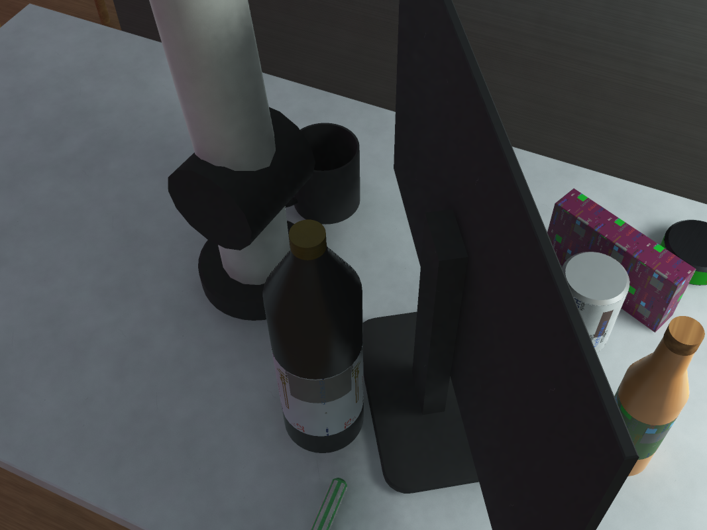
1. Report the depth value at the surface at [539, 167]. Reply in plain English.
113.9 cm or so.
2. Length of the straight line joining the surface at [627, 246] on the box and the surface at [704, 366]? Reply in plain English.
~16.6 cm
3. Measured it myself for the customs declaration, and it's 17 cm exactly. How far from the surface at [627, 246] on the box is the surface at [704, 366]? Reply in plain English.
17 cm
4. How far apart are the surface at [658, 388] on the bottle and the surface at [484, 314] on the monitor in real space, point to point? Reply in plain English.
It comes to 20.4 cm.
